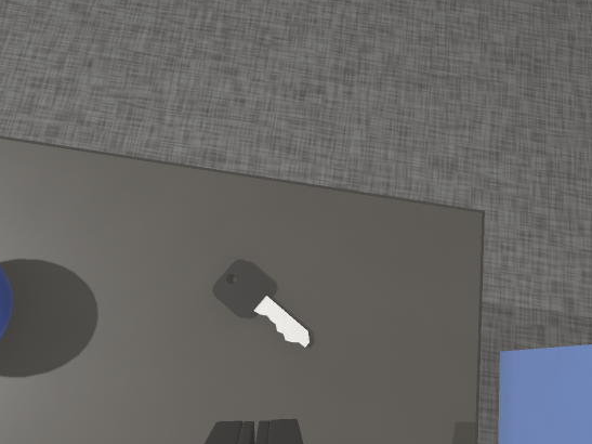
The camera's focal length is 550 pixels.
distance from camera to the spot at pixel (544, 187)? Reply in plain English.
Close to 1010 mm.

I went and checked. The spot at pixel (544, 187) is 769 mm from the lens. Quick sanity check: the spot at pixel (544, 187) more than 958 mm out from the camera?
No

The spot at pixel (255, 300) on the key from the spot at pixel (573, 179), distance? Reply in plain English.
It comes to 737 mm.

